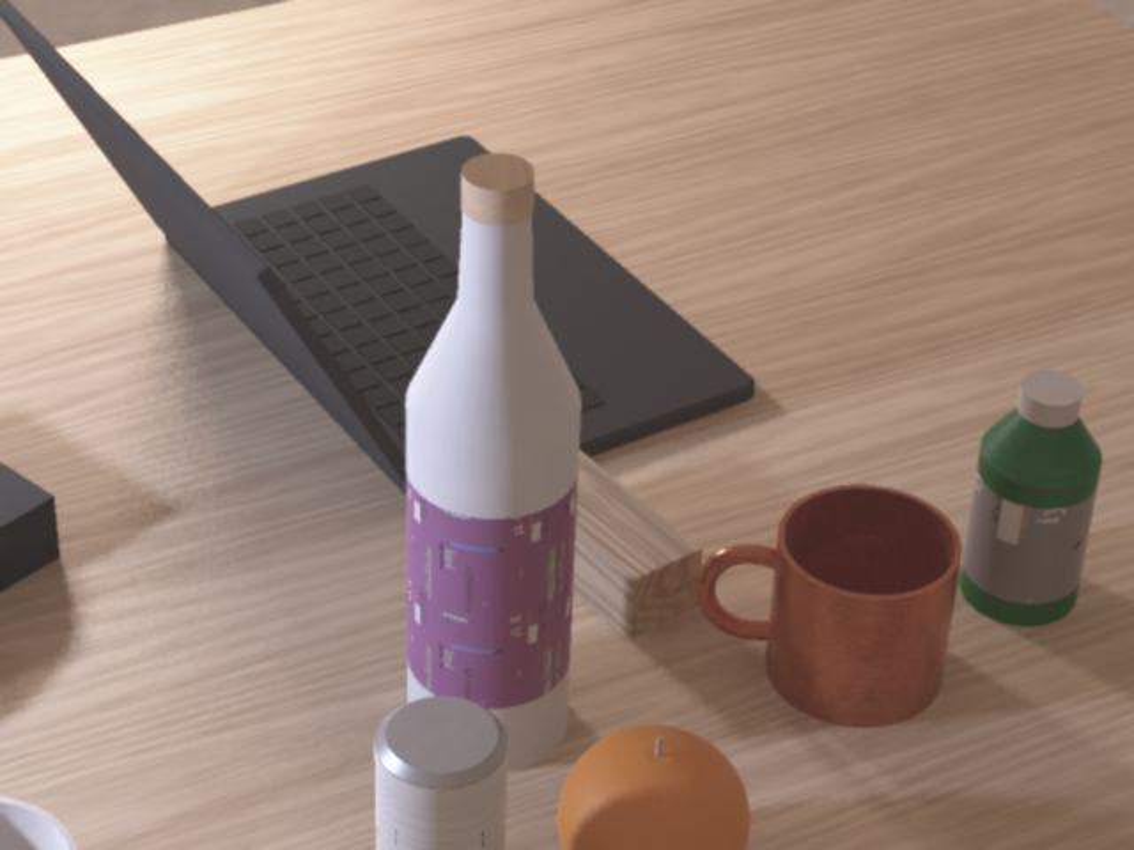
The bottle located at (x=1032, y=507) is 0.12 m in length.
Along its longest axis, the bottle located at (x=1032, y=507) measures 0.12 m.
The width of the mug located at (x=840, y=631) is 0.11 m.
